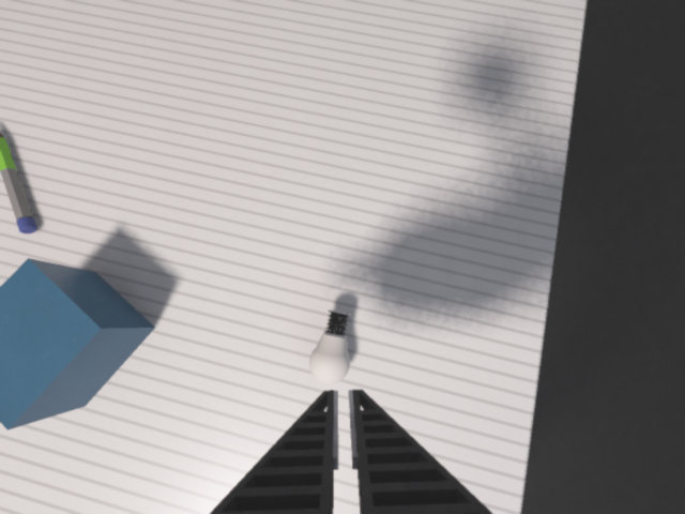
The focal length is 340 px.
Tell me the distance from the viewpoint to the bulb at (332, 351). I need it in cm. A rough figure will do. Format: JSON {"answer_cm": 18}
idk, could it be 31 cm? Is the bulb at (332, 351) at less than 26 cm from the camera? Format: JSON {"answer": true}
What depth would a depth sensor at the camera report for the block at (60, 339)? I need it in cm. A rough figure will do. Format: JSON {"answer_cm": 16}
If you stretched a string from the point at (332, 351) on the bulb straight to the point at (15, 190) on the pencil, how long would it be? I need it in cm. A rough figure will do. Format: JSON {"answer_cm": 23}
